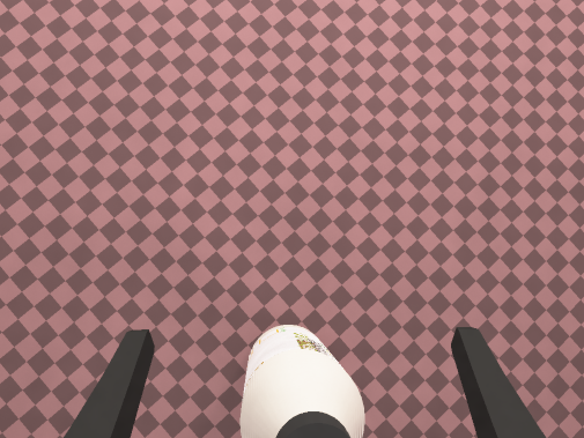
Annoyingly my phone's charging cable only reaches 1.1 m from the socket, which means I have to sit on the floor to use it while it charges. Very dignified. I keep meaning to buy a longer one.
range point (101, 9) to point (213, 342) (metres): 0.261
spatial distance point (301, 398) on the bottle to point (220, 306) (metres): 0.152
